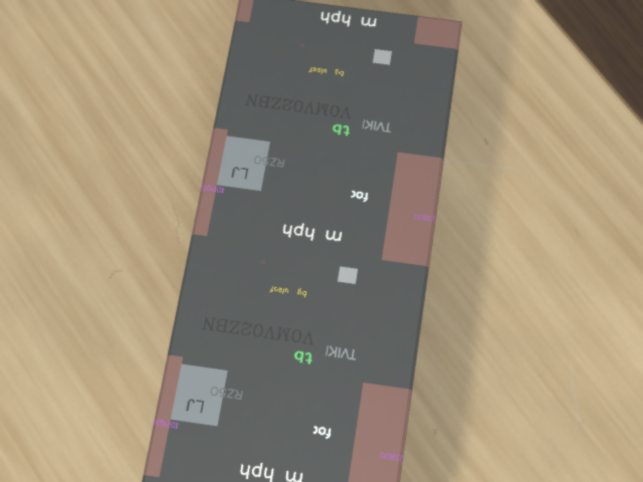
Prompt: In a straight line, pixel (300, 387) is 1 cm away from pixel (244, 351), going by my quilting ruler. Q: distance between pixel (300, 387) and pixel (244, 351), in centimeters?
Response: 1 cm

